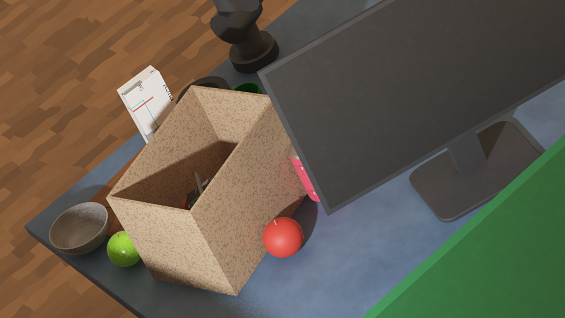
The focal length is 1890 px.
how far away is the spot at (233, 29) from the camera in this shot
12.6 ft
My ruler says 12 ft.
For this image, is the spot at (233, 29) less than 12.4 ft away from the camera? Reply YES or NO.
YES
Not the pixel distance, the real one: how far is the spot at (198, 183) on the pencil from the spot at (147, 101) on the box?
1.1 ft
